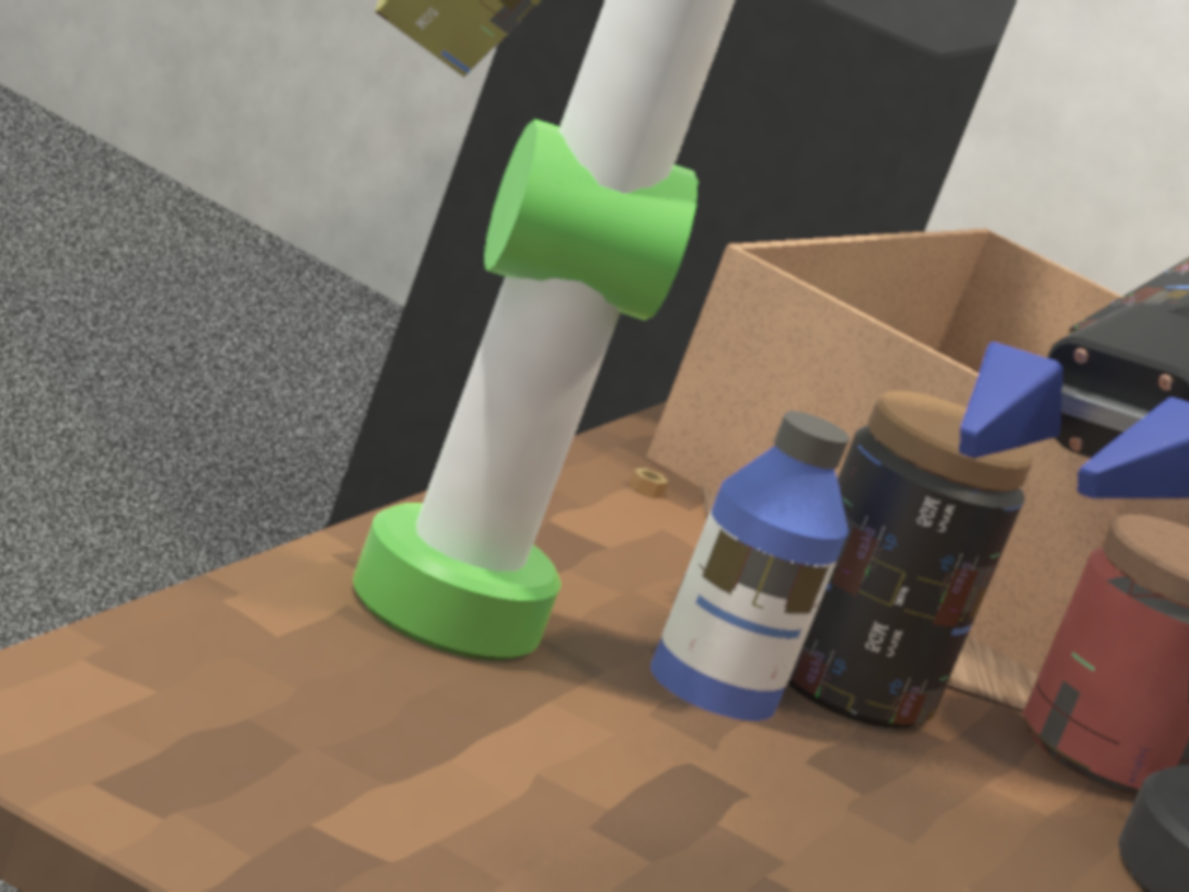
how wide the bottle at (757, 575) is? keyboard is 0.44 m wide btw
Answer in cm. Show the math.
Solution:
Distance: about 151.4 cm
Opposite edges: (701, 539), (823, 588)
Size in pixels = sqrt((823 - 701)^2 + (588 - 539)^2) = 131 px
Focal length: about 3530 px
Physical size = distance * size in pixels / focal length = 151.4 * 131 / 3530 = 5.6 cm
